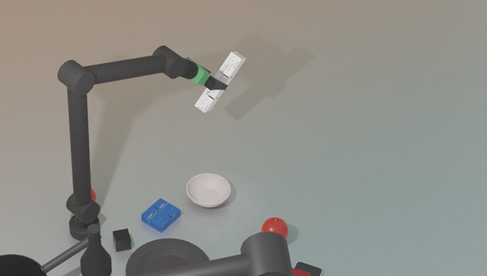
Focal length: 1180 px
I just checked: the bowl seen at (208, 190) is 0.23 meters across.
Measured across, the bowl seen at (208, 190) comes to 0.23 meters.
